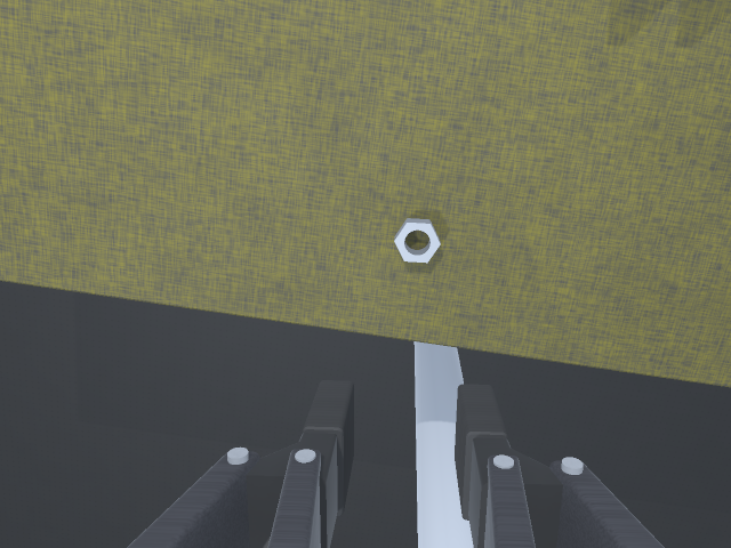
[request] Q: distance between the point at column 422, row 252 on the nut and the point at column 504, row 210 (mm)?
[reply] approx. 75 mm
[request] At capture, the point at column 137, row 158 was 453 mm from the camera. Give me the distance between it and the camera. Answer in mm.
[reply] 453 mm
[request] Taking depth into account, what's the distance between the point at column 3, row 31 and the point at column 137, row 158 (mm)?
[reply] approx. 129 mm
